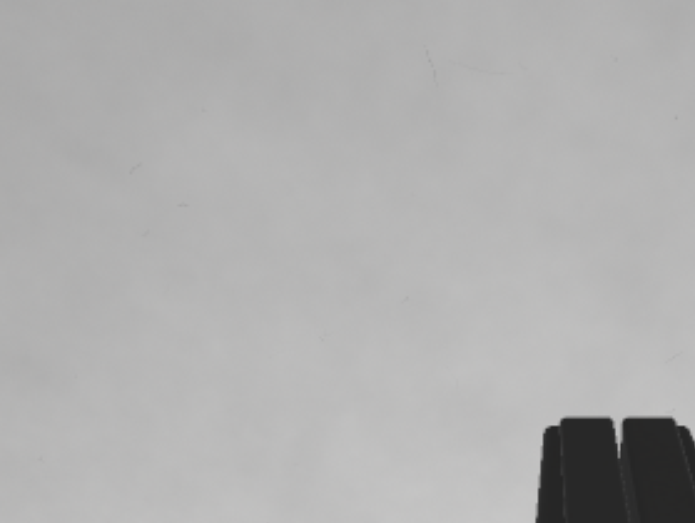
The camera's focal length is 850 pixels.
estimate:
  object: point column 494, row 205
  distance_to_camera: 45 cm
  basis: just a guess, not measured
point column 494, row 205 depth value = 40 cm
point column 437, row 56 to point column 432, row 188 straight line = 6 cm
